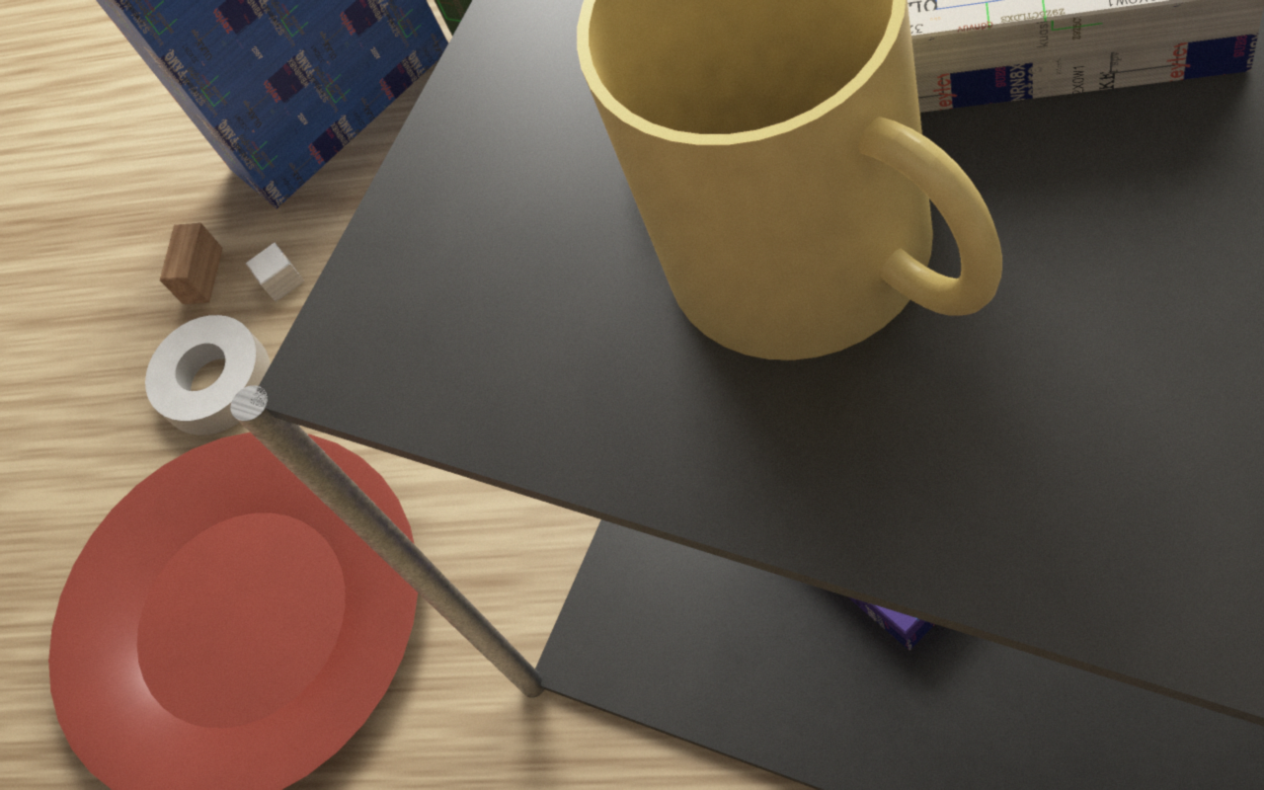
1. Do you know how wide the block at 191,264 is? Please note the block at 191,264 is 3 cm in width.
3 cm
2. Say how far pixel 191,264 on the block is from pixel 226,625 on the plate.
22 cm
